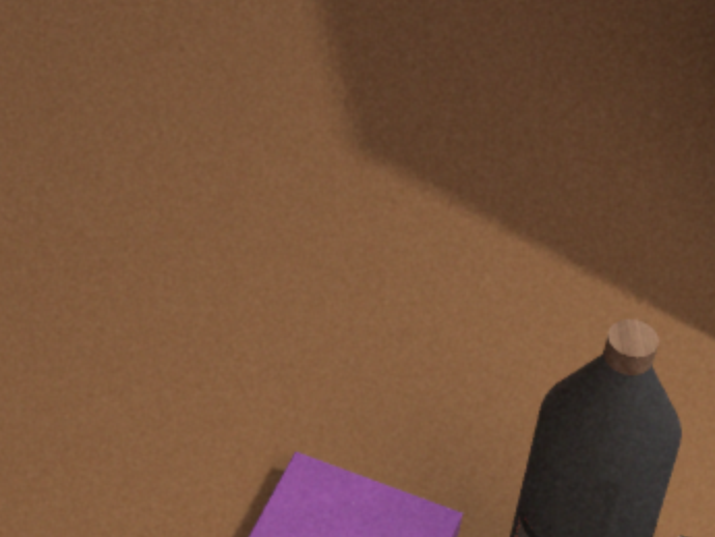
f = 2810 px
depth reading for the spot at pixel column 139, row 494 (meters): 1.9
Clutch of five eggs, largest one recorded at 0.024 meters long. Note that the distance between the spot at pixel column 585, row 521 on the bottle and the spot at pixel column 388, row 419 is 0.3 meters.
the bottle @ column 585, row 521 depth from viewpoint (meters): 1.6
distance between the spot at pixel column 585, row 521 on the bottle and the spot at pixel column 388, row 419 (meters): 0.3
